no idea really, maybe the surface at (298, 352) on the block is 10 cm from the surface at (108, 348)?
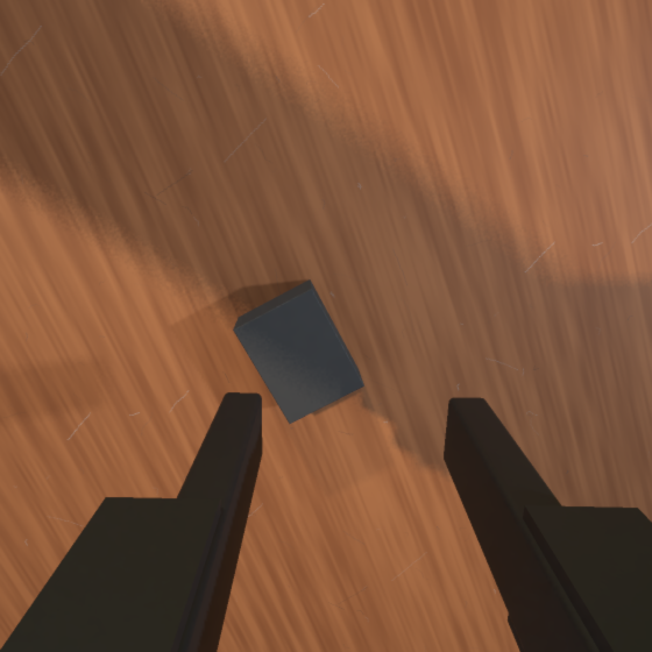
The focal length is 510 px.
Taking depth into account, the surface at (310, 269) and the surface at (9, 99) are 14 cm apart.
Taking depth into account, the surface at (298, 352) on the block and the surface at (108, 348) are 9 cm apart.
